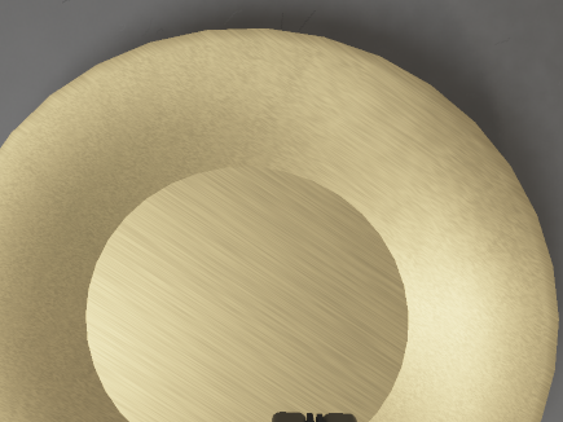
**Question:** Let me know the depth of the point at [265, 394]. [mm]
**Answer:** 217 mm.

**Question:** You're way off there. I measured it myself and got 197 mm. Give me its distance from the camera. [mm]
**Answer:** 197 mm.

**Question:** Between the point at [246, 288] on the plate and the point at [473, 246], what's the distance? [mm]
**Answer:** 65 mm.

